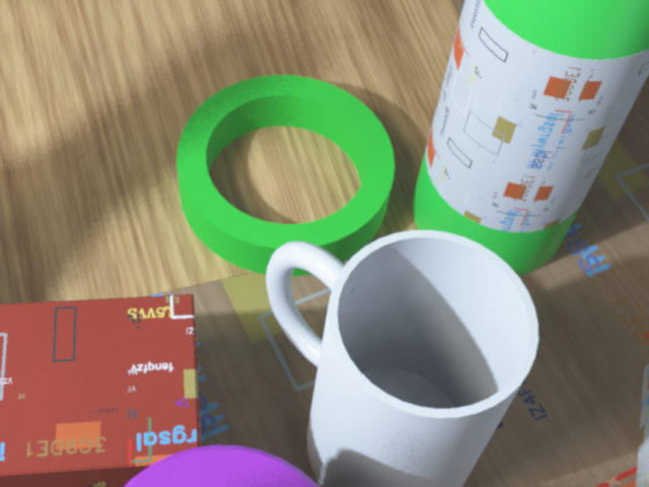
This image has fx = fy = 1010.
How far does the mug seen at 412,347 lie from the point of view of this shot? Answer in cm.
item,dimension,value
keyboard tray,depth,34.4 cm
42.4
